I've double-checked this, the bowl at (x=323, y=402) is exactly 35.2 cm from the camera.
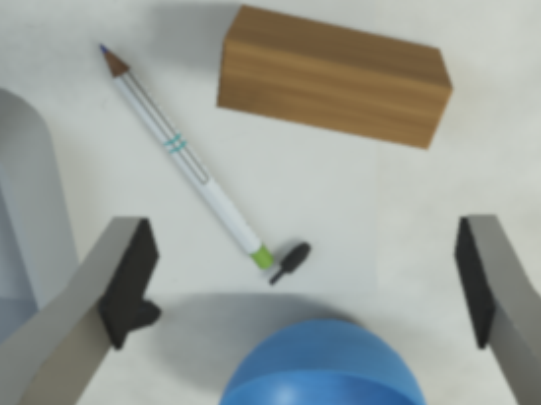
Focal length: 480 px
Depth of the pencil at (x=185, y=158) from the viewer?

22.7 cm

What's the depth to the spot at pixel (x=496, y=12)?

16.7 cm

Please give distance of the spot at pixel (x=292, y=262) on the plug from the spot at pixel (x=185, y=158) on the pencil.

8.3 cm

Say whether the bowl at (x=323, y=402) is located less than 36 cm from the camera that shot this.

yes

